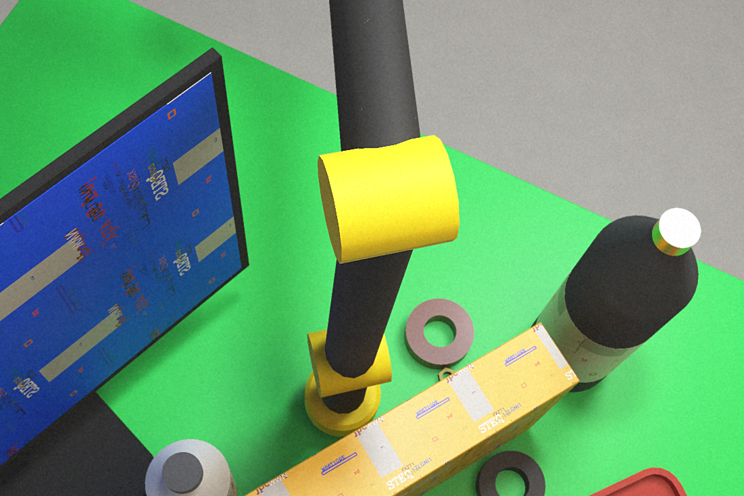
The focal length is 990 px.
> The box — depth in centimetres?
74 cm
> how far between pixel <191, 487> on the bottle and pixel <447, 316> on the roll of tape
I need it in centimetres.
31 cm
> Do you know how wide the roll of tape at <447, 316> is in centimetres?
7 cm
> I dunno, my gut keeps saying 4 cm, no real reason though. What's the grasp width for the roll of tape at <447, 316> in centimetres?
7 cm
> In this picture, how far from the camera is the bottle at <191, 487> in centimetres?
75 cm
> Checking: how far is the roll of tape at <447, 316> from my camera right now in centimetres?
97 cm
